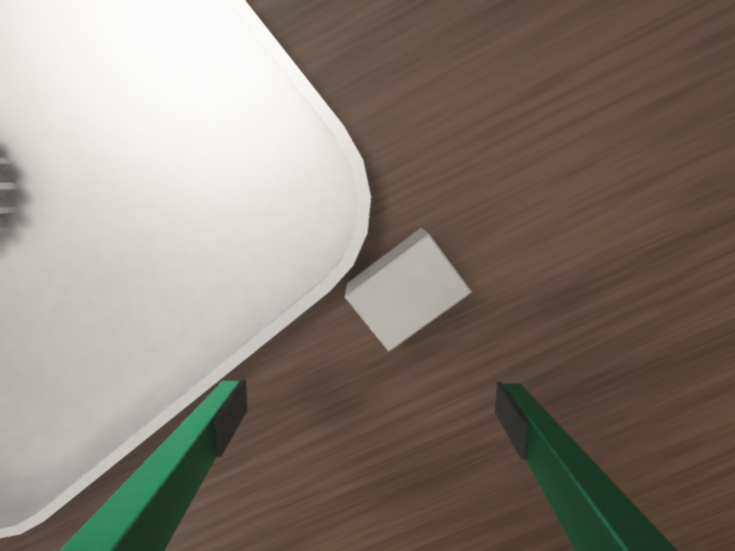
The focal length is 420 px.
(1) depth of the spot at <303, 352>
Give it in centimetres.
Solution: 18.1 centimetres.
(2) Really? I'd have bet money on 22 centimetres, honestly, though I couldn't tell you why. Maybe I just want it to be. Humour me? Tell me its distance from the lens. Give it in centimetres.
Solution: 18.1 centimetres.
